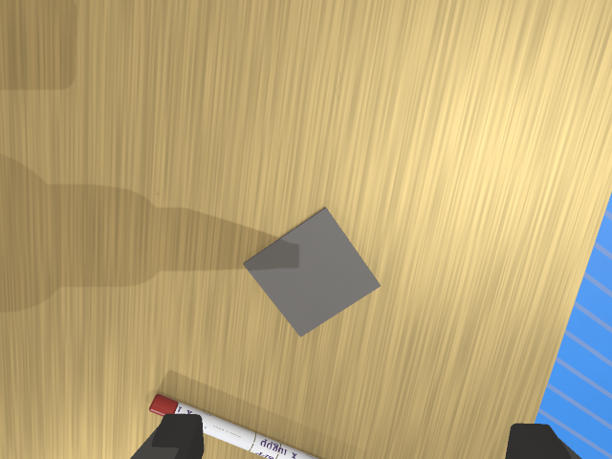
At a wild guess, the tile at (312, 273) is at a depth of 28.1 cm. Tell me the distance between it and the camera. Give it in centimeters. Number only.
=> 20.6
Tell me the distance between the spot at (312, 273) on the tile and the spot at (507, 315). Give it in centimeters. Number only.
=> 10.1
